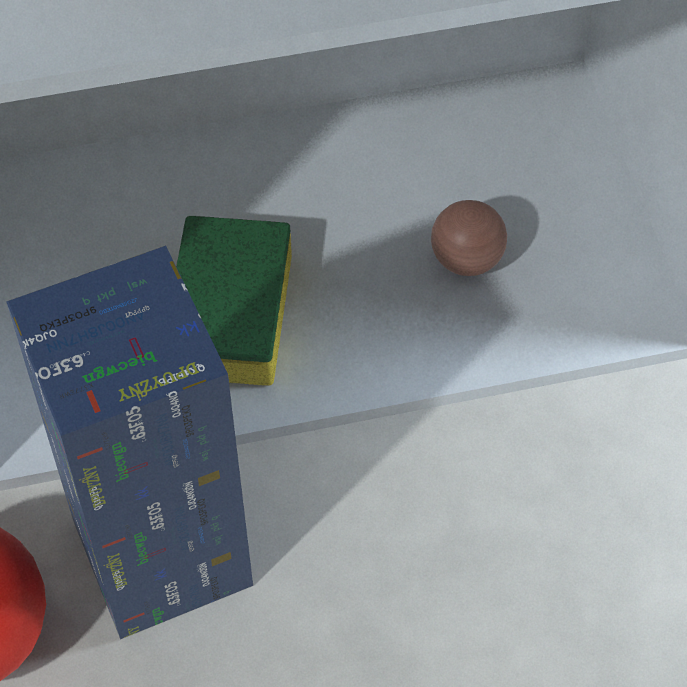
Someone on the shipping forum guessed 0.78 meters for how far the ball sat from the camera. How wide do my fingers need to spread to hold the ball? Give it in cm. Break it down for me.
Depth ≈ 92.1 cm
Edges: (442, 264), (495, 211)
Size in the image = √((495 − 442)² + (264 − 211)²) = 75 px
Focal length ≈ 1660 px
Real size = depth × size in the image ÷ focal length = 92.1 × 75 ÷ 1660 = 4.2 cm
